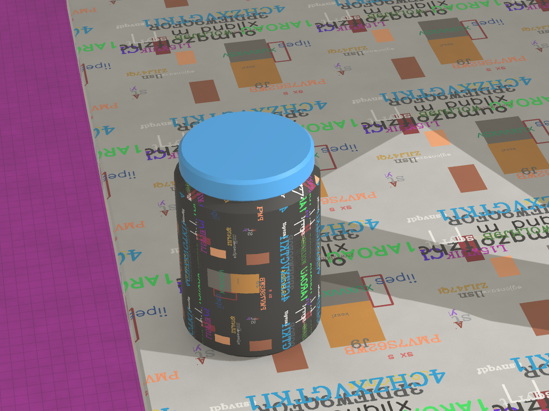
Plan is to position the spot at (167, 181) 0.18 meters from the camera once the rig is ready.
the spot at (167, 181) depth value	1.184 meters.
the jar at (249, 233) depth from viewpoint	0.954 meters.
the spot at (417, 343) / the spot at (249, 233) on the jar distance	0.144 meters.
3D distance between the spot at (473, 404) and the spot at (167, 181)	0.318 meters.
